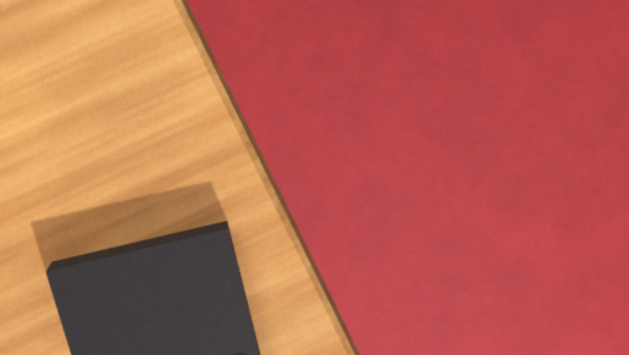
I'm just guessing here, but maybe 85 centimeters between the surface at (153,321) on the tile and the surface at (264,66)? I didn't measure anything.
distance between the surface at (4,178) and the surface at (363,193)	91.7 centimeters
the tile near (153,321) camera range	25 centimeters
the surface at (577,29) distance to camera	112.5 centimeters
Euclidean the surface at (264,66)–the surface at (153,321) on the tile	86.7 centimeters
